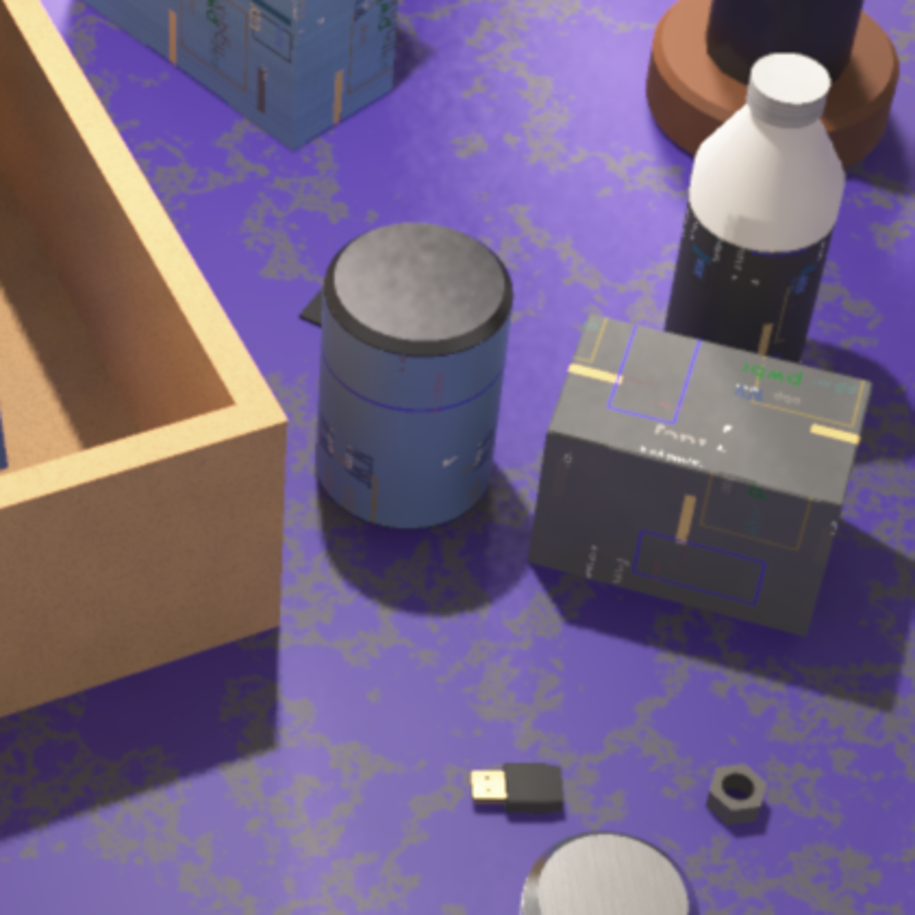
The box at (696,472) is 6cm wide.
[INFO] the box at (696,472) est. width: 6cm
